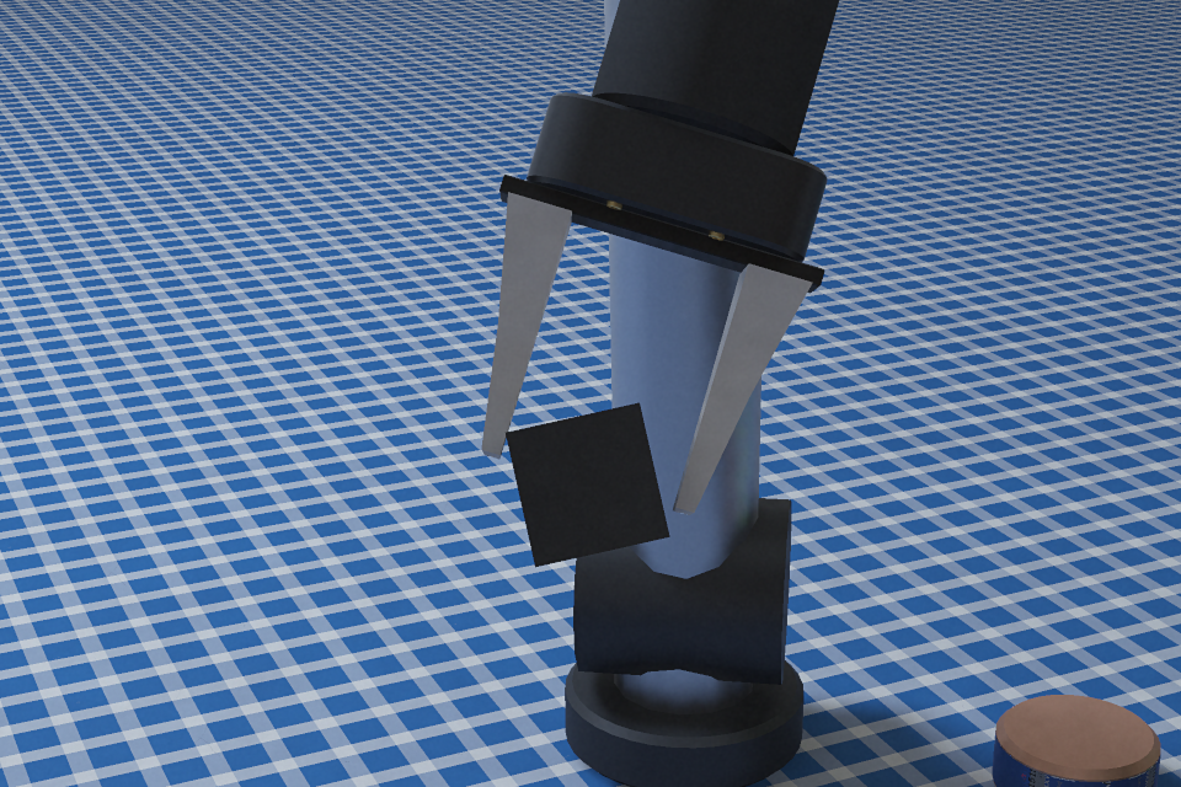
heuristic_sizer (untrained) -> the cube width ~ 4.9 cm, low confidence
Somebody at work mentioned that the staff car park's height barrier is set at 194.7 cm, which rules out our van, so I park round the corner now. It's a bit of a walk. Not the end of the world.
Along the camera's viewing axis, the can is 102.5 cm out.
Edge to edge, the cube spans 4.2 cm.
